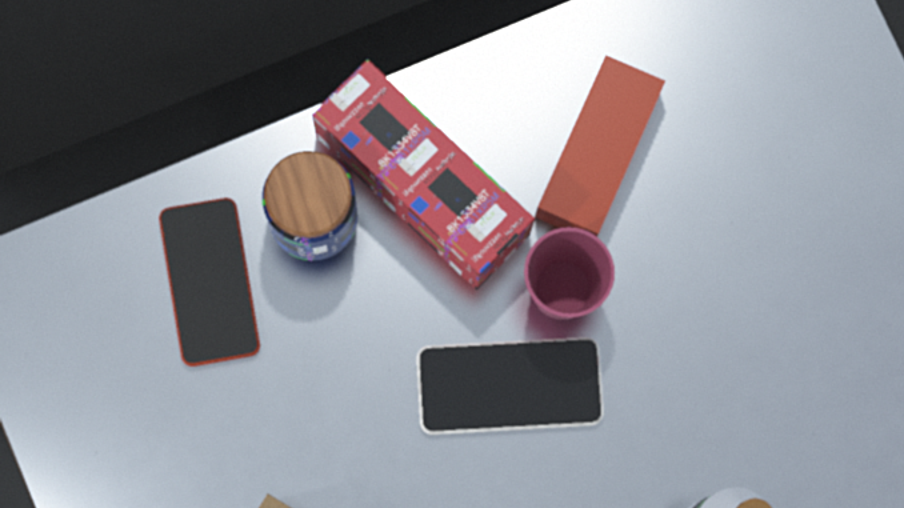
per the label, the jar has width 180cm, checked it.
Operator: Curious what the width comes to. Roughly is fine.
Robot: 180cm can't be right. It looks like about 8cm.
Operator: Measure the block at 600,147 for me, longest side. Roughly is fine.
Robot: 16cm
